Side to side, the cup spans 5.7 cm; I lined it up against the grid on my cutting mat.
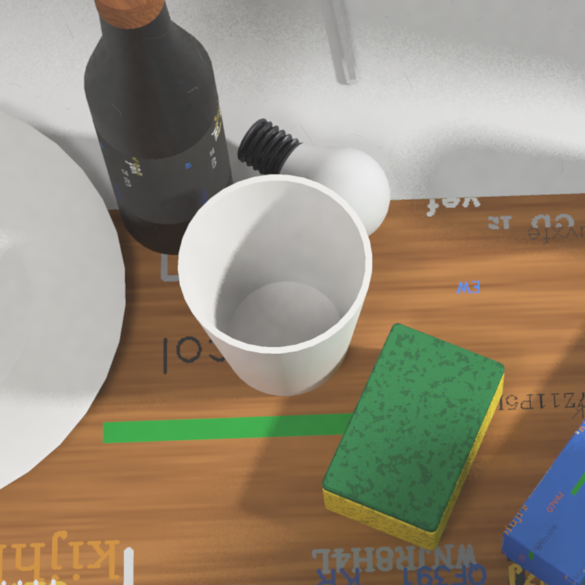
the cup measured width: 5.7 cm.
